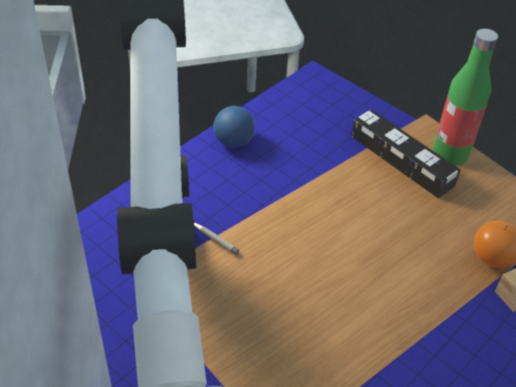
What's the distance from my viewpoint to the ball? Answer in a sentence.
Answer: It's 117.7 centimetres away.
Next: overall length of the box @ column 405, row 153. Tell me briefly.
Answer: Somewhere around 19.2 centimetres.
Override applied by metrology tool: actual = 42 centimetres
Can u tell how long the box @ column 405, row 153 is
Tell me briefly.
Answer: 42 centimetres, going by the figure you gave.
